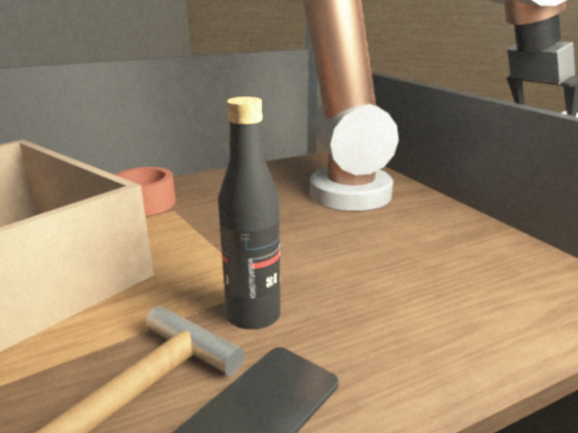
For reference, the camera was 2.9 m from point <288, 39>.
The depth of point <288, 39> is 2.9 m.
